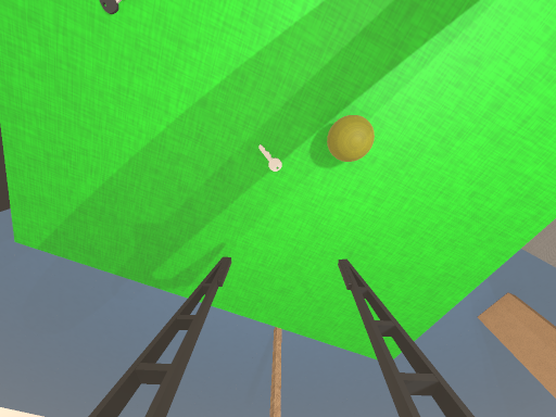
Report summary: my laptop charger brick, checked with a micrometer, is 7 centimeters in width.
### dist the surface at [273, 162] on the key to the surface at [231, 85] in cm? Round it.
Approx. 12 centimeters.

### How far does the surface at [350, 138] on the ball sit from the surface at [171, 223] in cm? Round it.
Approx. 34 centimeters.

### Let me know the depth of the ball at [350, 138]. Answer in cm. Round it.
Approx. 25 centimeters.

